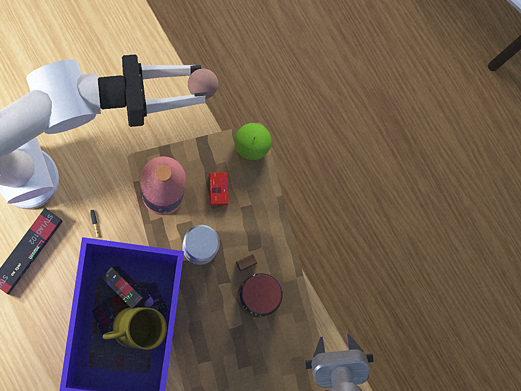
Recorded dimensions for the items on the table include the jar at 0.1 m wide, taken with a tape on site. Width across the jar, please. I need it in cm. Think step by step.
Real size ~ 10.0 cm (as stated)
So the width is 10.0 cm.
